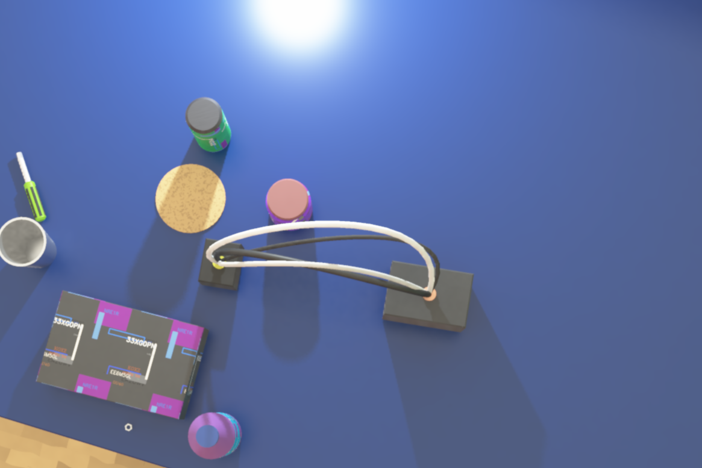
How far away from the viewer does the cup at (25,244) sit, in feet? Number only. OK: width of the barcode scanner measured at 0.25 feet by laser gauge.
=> 6.3
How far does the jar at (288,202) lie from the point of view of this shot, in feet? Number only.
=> 6
